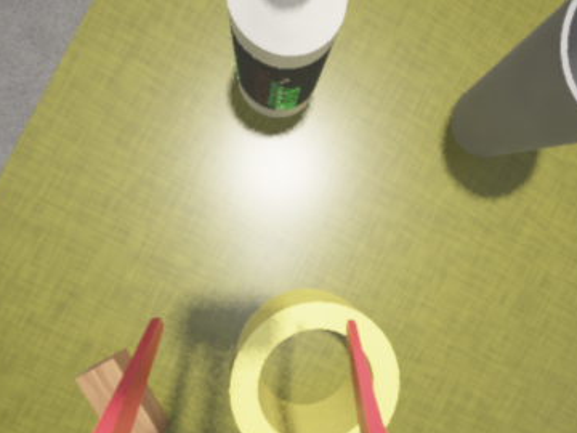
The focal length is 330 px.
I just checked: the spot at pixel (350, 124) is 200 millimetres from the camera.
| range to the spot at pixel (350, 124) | 200 millimetres |
